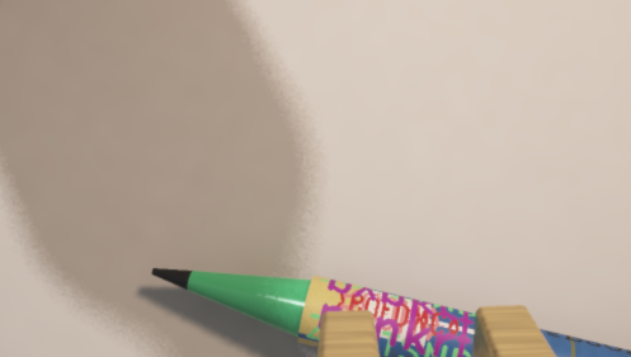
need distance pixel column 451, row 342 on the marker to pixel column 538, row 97 approx. 5.7 cm
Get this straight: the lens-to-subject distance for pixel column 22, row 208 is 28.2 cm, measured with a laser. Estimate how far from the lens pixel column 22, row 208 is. 28.2 cm
